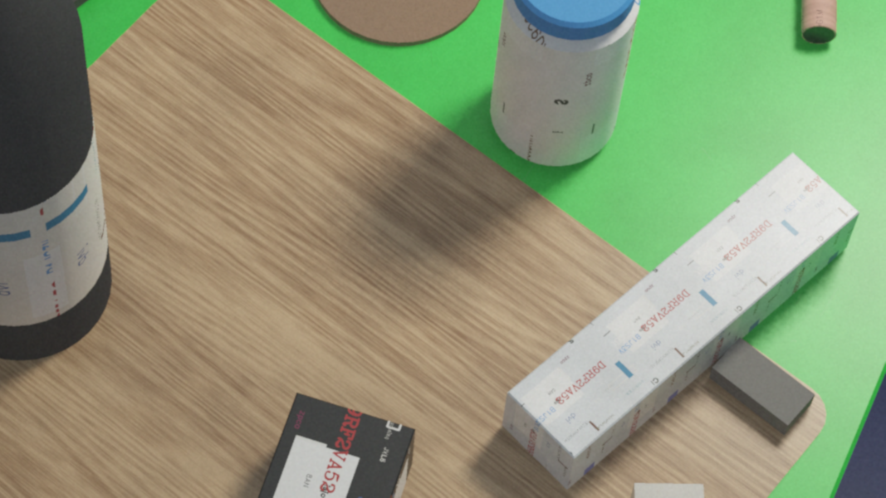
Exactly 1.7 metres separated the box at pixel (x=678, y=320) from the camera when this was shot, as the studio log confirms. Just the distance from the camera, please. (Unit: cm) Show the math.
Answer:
Depth = 170.0 cm (from the question)
There's nothing to calculate: the depth is 170.0 cm.
